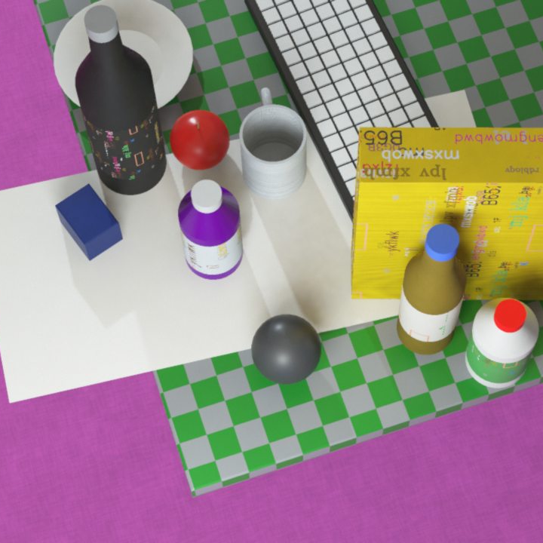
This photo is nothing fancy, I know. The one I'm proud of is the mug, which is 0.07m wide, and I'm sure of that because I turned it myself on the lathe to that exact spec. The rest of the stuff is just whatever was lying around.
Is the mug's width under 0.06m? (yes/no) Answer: no
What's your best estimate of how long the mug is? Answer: 0.1m
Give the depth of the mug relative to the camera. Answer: 1.82m
